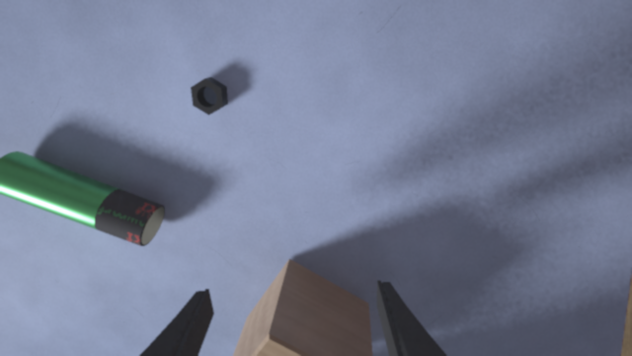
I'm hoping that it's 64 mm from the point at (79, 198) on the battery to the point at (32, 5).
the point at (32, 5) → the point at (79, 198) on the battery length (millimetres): 81
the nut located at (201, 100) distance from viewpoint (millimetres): 137
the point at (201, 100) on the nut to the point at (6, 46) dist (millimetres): 88
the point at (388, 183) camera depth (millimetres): 148
